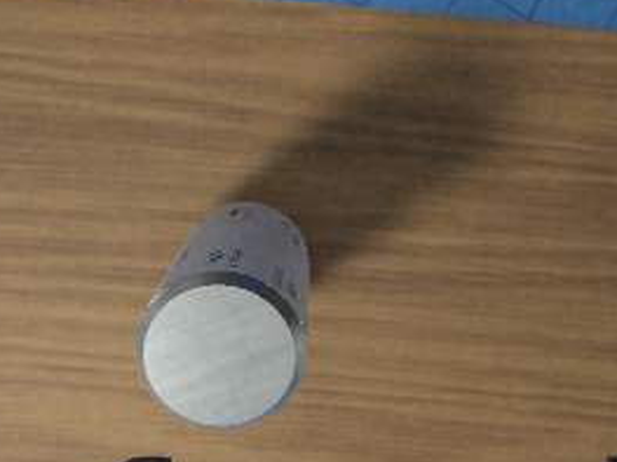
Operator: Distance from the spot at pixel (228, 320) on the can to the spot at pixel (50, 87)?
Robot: Around 17.6 cm, point to point.
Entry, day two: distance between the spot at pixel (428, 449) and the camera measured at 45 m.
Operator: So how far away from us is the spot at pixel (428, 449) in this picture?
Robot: That 45 m doesn't fit this picture. I'd estimate 45 cm.
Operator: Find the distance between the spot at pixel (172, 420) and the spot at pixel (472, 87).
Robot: That's roughly 24.7 cm.
